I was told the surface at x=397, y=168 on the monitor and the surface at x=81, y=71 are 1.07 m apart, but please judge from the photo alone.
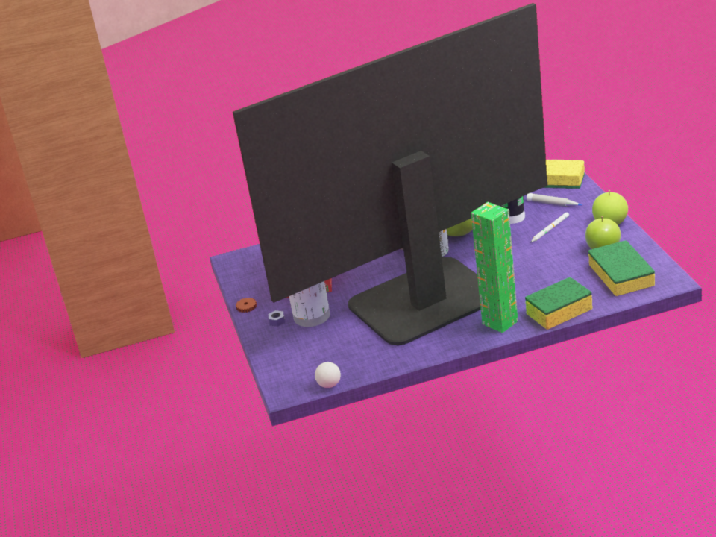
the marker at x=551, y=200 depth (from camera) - 2.37 m
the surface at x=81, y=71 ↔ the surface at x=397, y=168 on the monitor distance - 1.42 m
